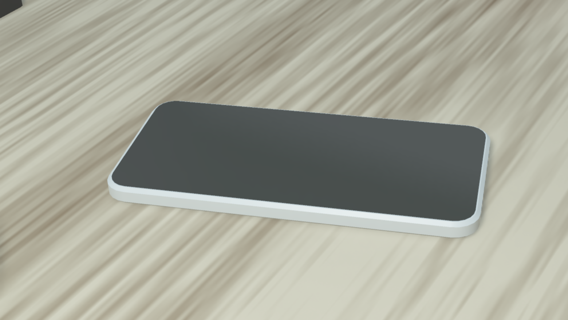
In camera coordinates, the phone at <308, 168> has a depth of 16.8 in.
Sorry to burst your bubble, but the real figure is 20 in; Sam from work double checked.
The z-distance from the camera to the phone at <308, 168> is 20 in.
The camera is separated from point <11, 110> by 23.2 in.
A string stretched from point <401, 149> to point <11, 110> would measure 9.1 in.
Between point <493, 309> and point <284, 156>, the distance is 5.5 in.
